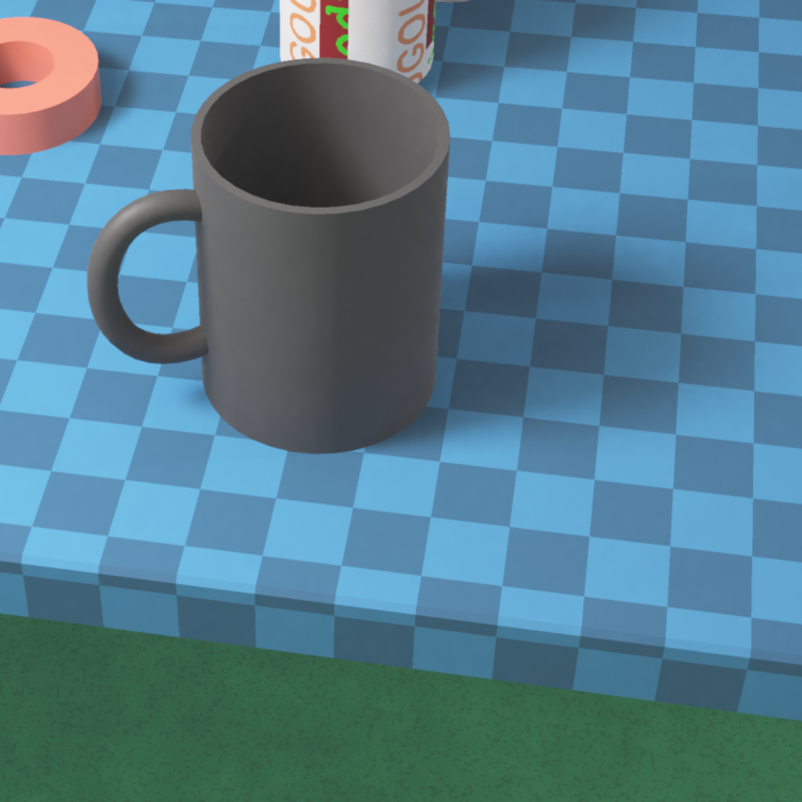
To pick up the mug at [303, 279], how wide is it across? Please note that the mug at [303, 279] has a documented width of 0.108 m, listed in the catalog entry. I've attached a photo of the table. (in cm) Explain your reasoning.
Physical span = 10.8 cm, as given
So the width is 10.8 cm.
